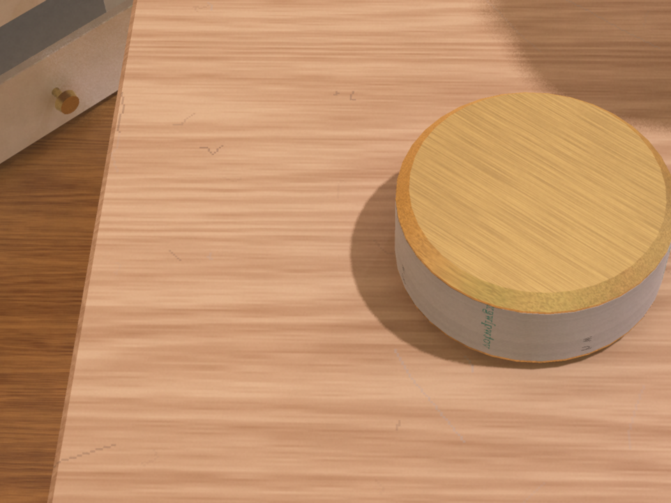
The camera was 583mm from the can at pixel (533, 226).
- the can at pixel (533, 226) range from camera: 583mm
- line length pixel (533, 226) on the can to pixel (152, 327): 168mm
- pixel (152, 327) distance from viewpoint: 617mm
